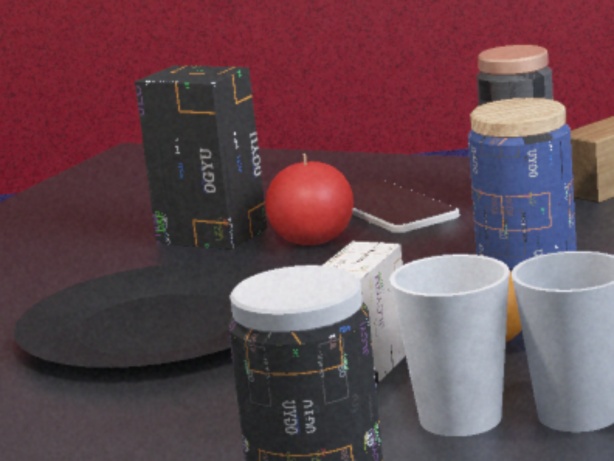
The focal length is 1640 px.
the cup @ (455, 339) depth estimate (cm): 108.9
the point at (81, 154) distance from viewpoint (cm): 470
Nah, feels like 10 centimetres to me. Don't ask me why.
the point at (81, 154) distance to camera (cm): 470
